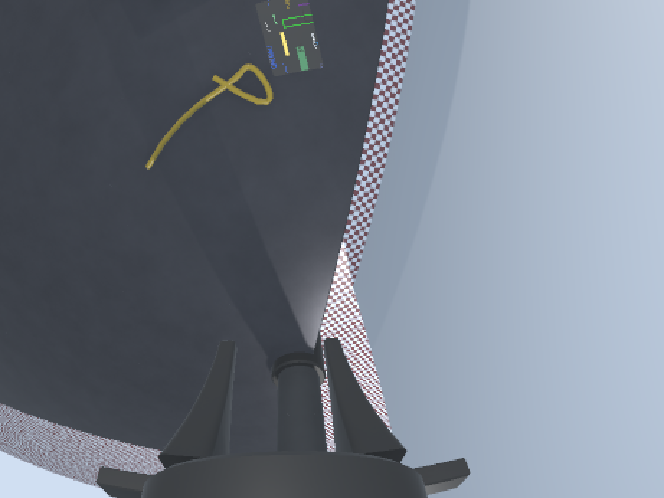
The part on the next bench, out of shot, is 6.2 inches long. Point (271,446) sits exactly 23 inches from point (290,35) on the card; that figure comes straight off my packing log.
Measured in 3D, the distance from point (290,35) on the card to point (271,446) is 23 inches.
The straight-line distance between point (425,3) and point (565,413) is 35.7 inches.
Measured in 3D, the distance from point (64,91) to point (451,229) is 23.6 inches.
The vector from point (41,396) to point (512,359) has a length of 30.6 inches.
